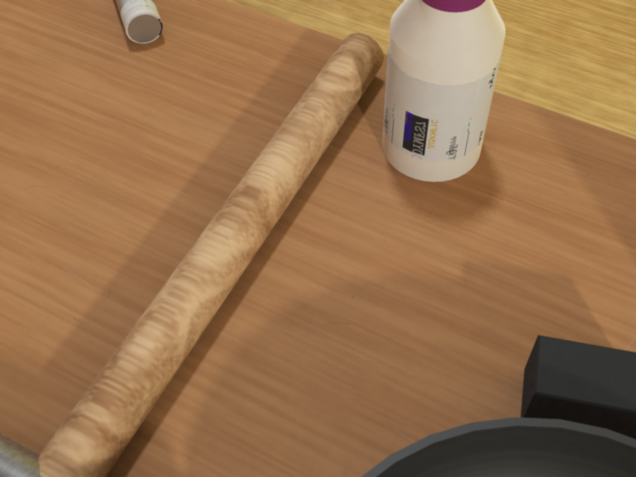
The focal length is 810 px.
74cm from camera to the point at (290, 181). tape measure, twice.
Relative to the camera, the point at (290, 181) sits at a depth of 74cm.
